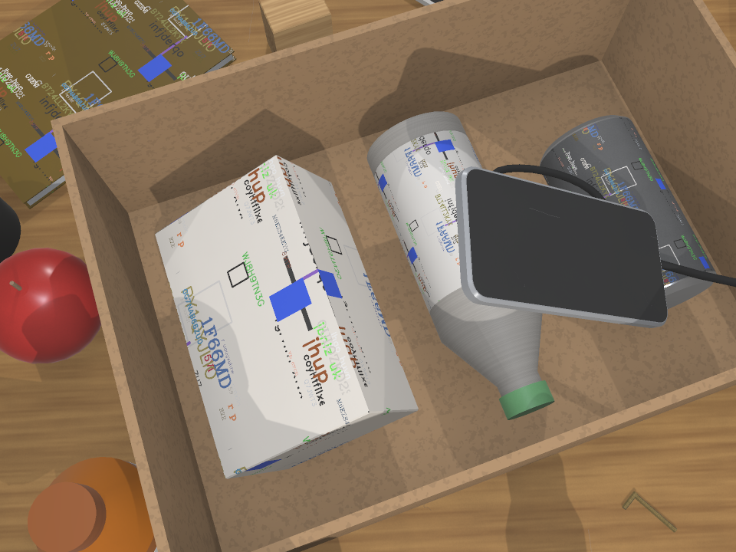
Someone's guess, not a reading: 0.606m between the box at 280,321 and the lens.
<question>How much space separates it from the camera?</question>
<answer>I'd say 0.404m.</answer>
